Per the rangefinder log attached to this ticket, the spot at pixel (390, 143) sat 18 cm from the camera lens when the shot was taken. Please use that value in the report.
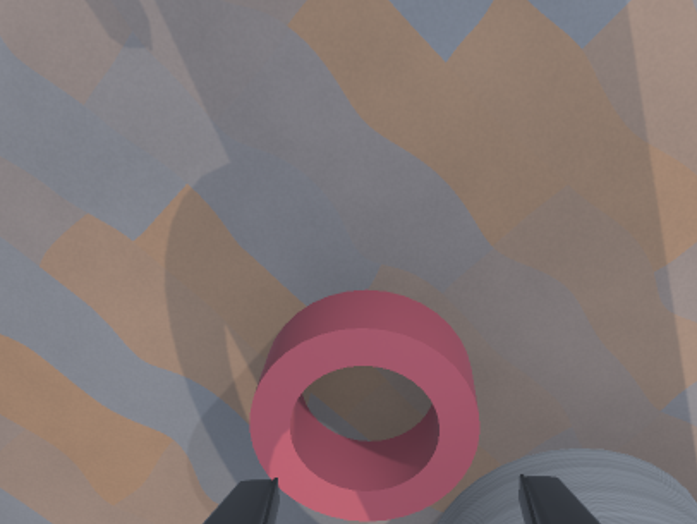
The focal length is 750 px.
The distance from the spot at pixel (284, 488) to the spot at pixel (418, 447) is 3.7 cm.
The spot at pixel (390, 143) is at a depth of 18 cm.
